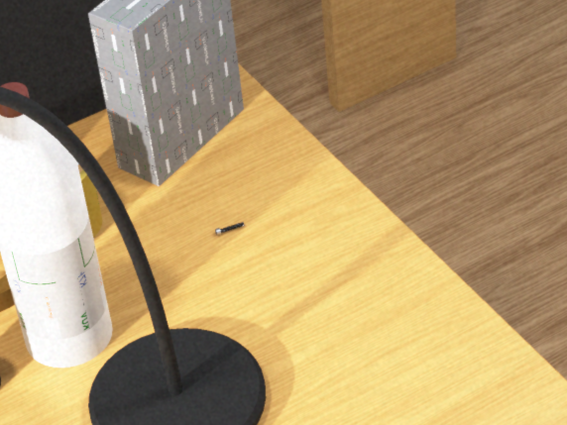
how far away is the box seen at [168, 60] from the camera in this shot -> 175 cm
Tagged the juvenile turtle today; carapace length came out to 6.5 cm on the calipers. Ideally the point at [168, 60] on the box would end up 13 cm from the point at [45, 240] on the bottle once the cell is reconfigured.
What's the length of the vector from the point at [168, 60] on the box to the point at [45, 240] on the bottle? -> 31 cm
